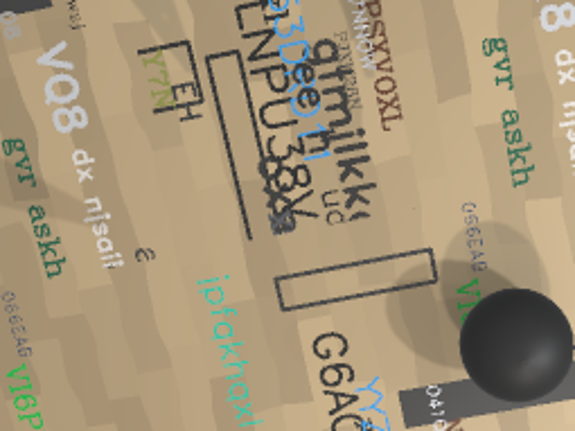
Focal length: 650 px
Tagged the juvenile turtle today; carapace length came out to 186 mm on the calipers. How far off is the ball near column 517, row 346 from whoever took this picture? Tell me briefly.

It's 213 mm away.

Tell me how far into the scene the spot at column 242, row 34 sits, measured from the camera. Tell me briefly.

I'd estimate 263 mm.

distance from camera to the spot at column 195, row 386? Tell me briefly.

It's about 284 mm away.

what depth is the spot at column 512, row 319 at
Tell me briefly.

I'd estimate 217 mm.

